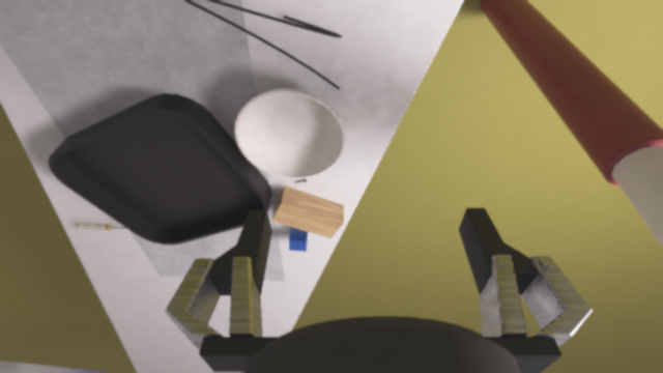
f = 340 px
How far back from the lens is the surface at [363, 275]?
2.11 m
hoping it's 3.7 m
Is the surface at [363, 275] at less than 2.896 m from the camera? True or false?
True
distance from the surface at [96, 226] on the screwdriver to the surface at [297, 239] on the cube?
0.395 m
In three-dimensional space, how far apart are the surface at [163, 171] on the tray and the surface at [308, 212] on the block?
0.245 m
